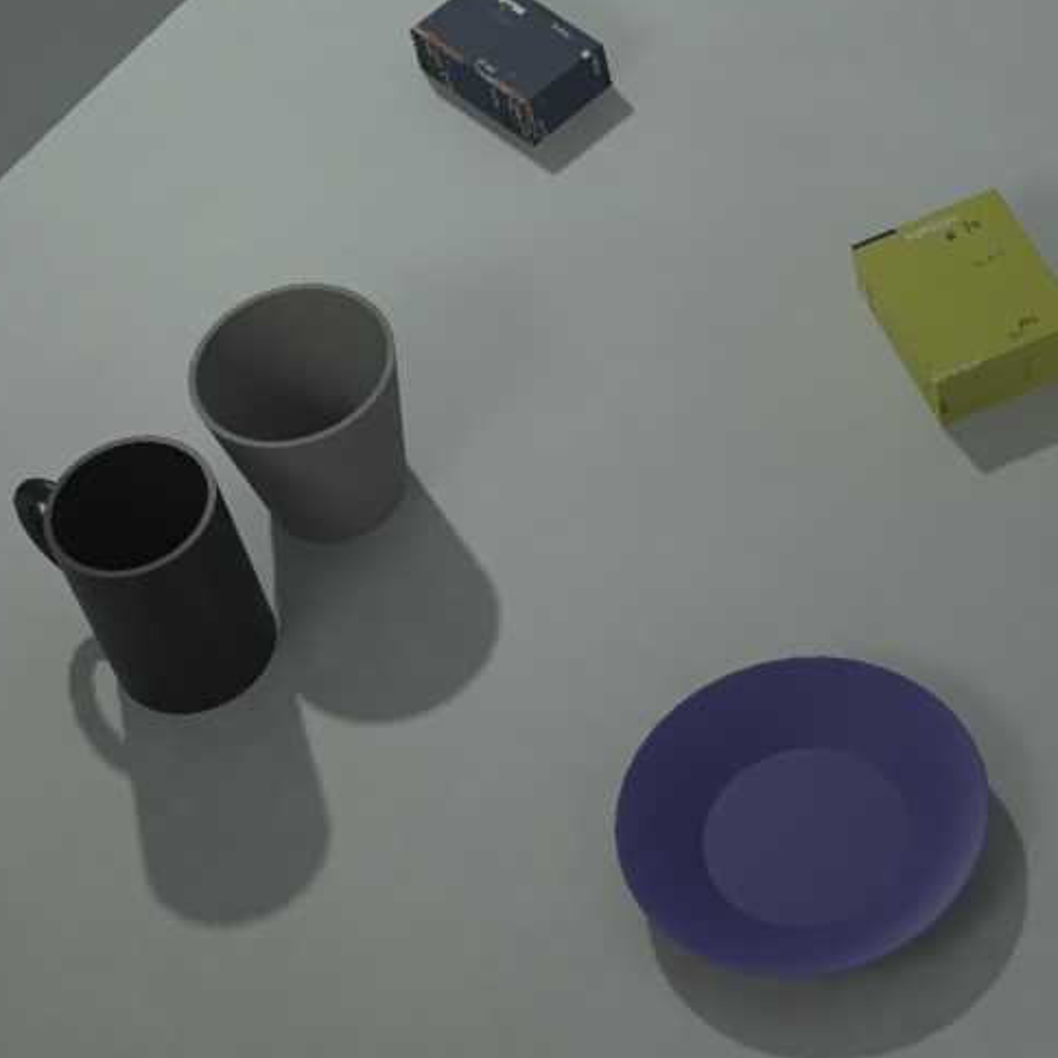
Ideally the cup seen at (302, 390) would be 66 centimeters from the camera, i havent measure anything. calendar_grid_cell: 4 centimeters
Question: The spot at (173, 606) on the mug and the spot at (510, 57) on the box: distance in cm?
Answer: Roughly 35 centimeters.

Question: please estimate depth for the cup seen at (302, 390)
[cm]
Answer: Roughly 138 centimeters from the viewpoint.

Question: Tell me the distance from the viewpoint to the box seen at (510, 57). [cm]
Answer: Looks like 148 centimeters.

